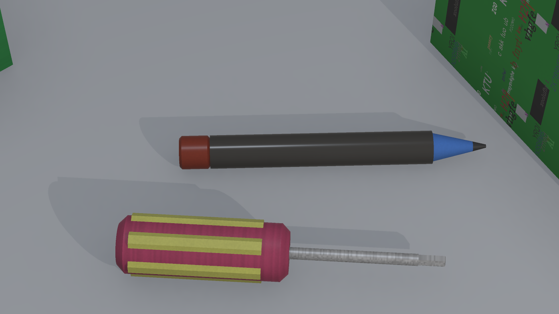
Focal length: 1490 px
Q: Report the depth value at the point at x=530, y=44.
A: 55.9 centimetres.
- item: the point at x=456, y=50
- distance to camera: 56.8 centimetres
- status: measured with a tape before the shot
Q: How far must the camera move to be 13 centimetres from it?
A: 43.8 centimetres.
